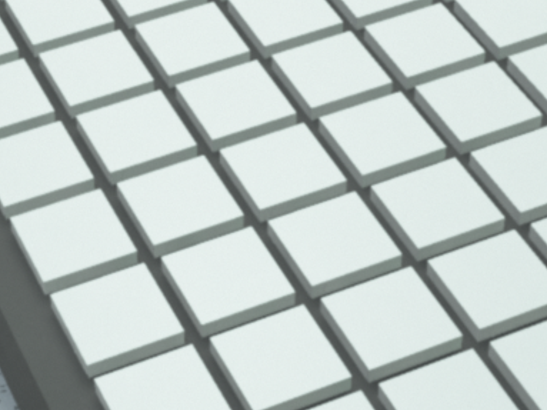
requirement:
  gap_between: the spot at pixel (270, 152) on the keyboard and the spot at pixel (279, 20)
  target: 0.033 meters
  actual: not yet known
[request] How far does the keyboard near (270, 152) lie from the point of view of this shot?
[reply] 0.3 meters
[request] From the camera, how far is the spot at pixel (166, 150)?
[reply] 0.301 meters
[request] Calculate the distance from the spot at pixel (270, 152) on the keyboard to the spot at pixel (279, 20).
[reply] 0.036 meters
